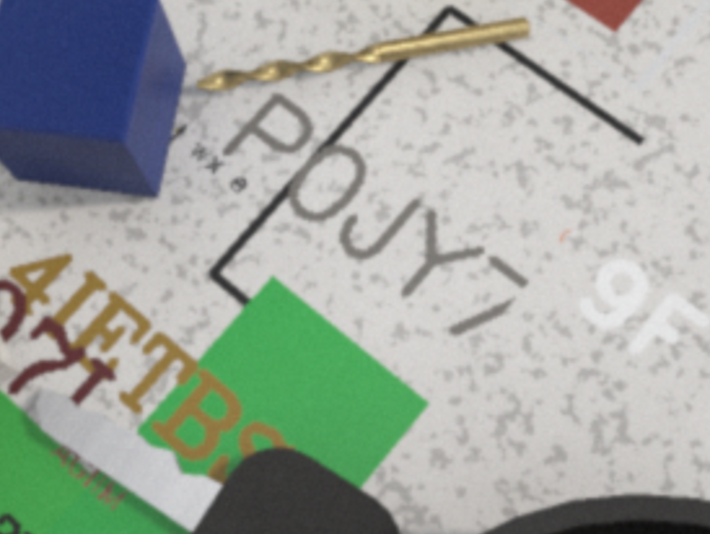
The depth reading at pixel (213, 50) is 17.7 cm.
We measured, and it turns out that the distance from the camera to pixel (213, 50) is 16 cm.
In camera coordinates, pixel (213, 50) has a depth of 16 cm.
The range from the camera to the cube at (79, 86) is 13.6 cm.
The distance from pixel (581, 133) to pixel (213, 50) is 5.5 cm.
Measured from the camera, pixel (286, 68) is 15.6 cm away.
